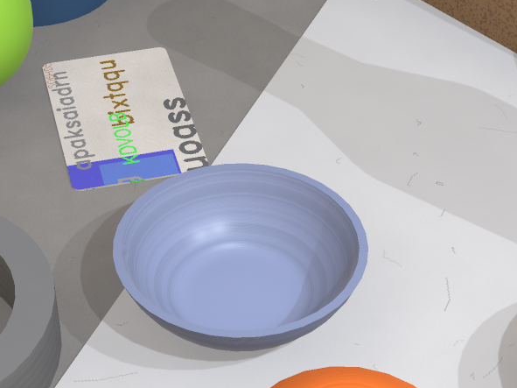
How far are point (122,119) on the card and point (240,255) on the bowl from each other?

0.098m

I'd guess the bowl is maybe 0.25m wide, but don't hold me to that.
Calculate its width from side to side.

0.084m

